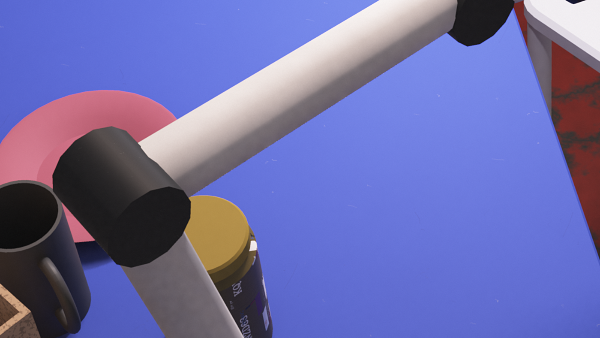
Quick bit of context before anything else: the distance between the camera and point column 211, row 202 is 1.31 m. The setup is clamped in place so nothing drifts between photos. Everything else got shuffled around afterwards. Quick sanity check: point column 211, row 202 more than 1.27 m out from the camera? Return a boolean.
true
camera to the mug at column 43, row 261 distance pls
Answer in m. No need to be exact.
1.33
